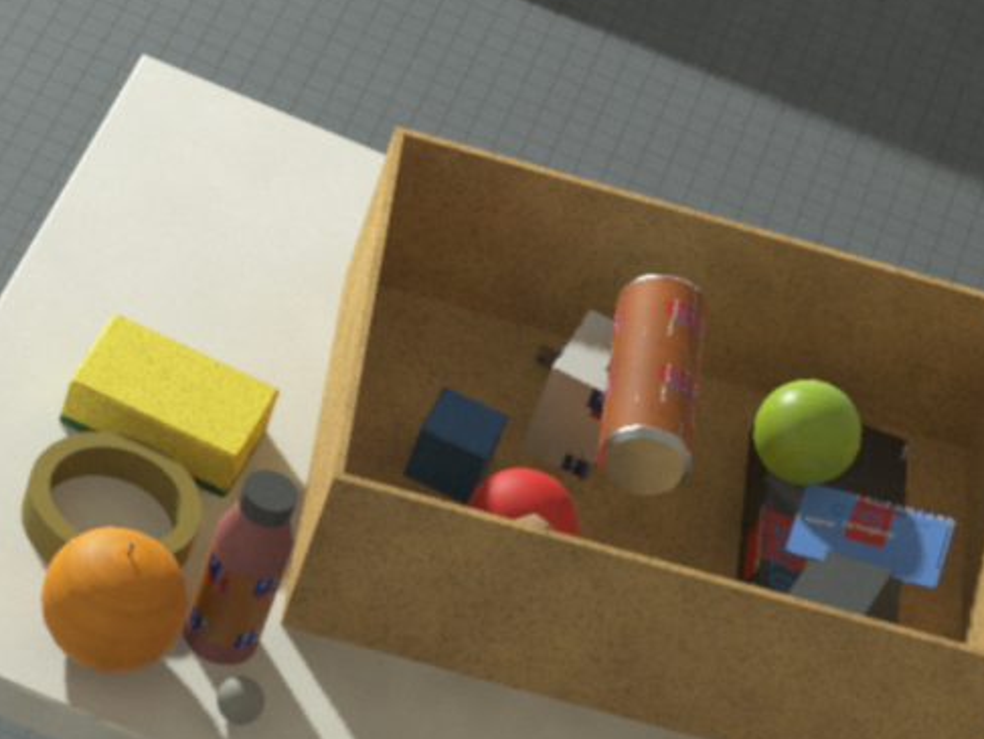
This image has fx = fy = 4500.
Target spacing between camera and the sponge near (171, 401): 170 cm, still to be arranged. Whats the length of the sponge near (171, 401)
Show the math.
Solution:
Depth ≈ 254.7 cm
Endpoints: (82, 364), (256, 446)
Size in the image = sqrt((256 - 82)^2 + (446 - 364)^2) = 192 px
Physical size = depth * size in the image / focal length = 254.7 * 192 / 4500 = 10.9 cm
